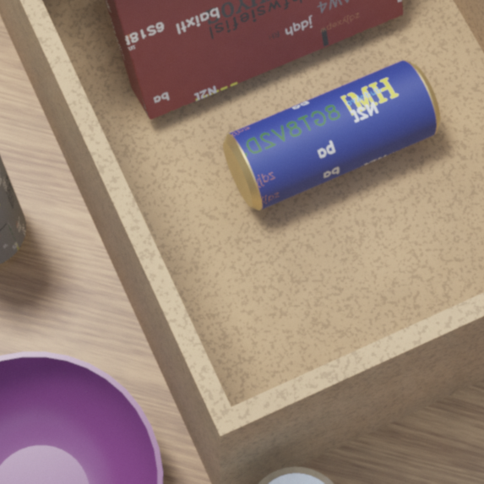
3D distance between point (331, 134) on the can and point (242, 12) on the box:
97 millimetres
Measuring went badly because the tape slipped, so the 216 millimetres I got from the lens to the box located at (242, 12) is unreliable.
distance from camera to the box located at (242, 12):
863 millimetres
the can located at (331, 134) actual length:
138 millimetres
